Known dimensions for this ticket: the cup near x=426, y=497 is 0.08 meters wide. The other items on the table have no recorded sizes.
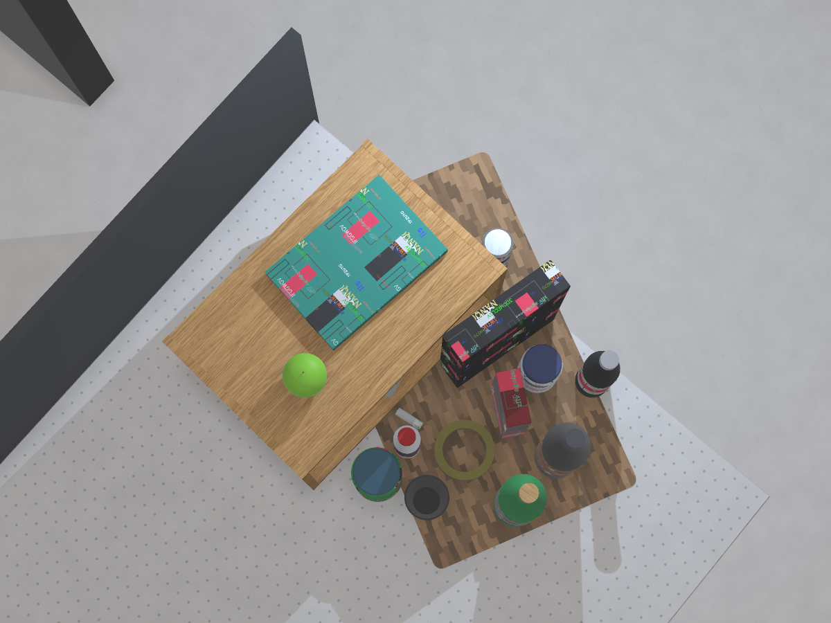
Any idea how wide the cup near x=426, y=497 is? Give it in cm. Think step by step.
True size = 8.0 cm (your figure)
No estimate is needed, so the answer is 8.0 cm.
